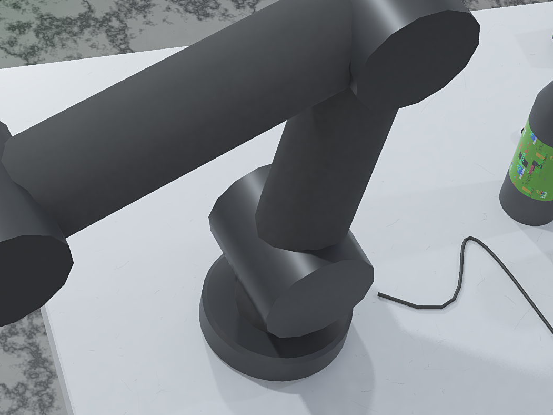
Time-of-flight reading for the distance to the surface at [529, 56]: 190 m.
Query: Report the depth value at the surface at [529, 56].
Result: It looks closer to 190 centimetres, so I'd double-check that 190 m.
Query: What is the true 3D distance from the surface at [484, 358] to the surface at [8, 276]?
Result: Approx. 57 centimetres.
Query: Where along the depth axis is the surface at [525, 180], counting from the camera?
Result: Approx. 173 centimetres.
